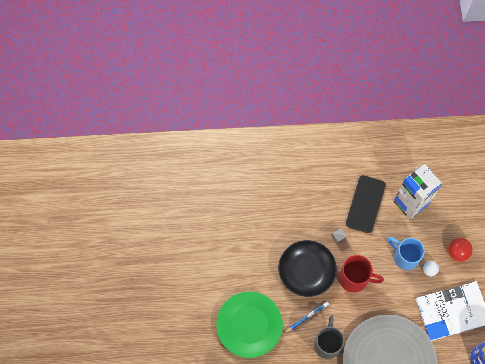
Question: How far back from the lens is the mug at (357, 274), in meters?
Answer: 2.45m

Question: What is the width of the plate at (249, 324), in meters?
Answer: 0.18m

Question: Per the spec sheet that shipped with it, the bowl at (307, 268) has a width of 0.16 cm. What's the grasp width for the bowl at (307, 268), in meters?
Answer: That 0.16 cm doesn't fit this picture. I'd estimate 0.16m.

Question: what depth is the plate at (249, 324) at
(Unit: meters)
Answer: 2.4m

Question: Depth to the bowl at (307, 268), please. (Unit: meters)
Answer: 2.46m

